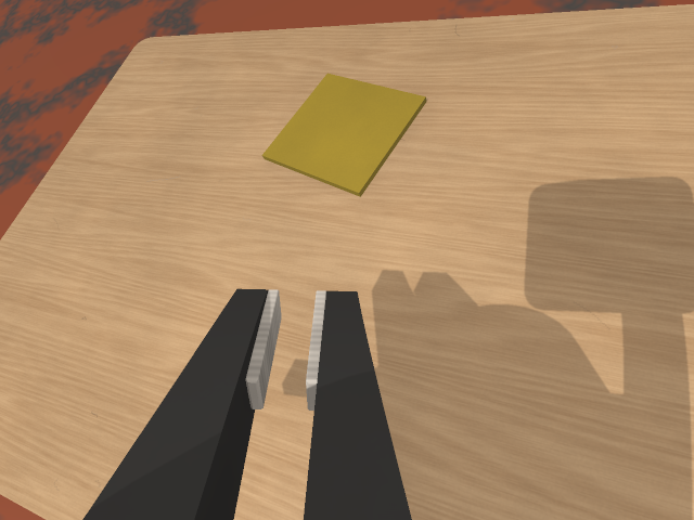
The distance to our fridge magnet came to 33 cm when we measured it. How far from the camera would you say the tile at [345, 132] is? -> roughly 19.8 cm
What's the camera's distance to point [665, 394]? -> roughly 12.1 cm
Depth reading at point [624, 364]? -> roughly 12.7 cm
